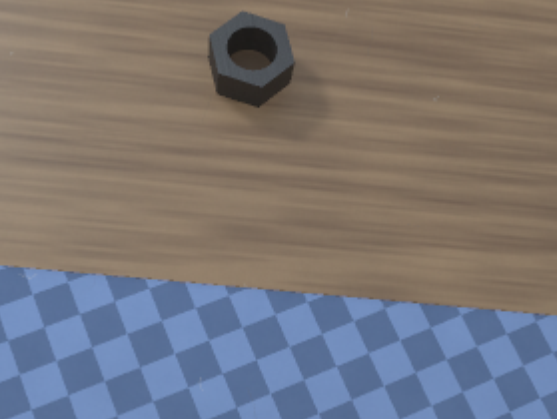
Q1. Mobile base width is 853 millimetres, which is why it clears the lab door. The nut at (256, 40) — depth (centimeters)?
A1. 36.4 centimeters.

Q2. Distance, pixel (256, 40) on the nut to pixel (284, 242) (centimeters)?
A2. 8.9 centimeters.

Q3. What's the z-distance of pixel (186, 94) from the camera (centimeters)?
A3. 35.9 centimeters.

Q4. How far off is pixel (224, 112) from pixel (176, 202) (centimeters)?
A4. 4.6 centimeters.

